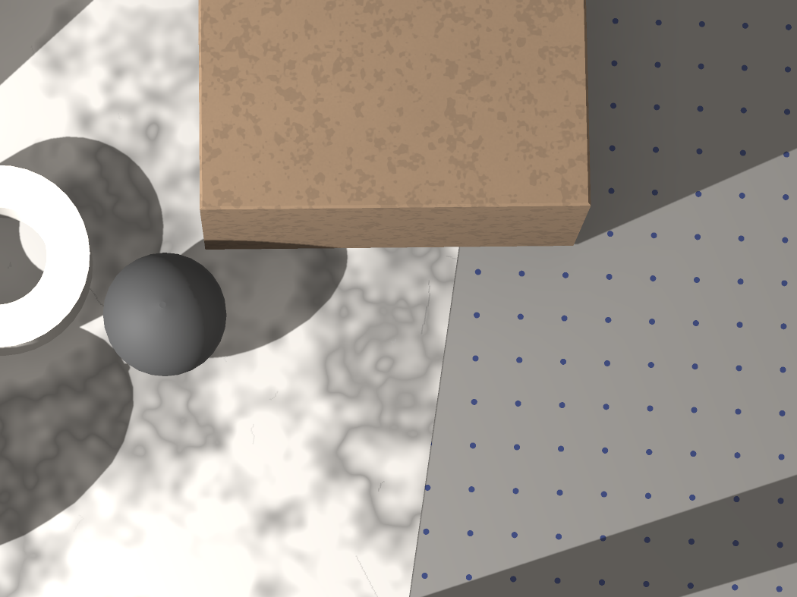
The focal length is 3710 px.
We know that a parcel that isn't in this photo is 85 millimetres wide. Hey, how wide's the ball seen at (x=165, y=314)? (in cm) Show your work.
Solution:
Distance ≈ 118.7 cm
Edge pixels: (106, 333), (222, 295)
Size in the image = sqrt((222 - 106)^2 + (333 - 295)^2) = 122 px
True size = distance * size in the image / focal length = 118.7 * 122 / 3710 = 3.9 cm
